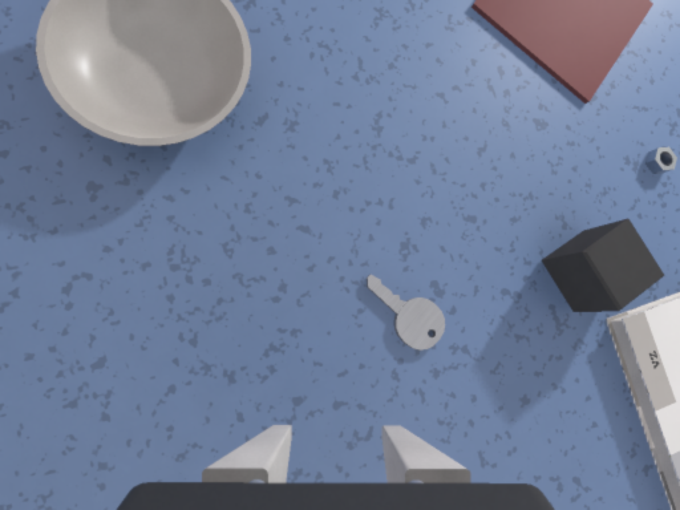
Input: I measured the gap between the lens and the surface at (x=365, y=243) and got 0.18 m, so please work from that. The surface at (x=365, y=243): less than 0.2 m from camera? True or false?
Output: True
